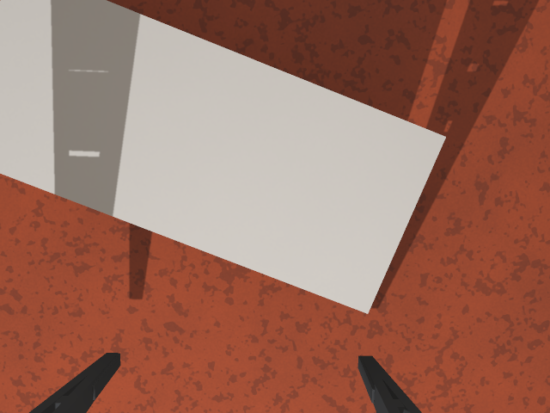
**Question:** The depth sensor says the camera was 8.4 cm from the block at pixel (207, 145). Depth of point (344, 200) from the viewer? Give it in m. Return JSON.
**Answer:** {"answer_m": 0.085}

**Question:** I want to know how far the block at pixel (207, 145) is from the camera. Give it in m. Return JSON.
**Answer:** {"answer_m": 0.084}

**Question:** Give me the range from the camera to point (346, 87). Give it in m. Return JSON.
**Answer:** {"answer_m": 0.113}

